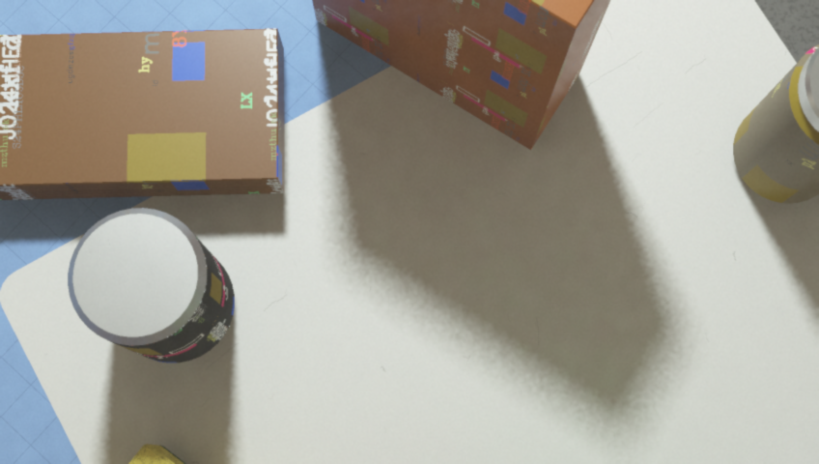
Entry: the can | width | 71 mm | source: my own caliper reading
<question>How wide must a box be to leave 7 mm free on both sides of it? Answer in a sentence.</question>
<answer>Going by the figure you gave, it's 85 mm.</answer>
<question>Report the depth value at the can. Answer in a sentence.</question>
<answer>That's 615 mm.</answer>
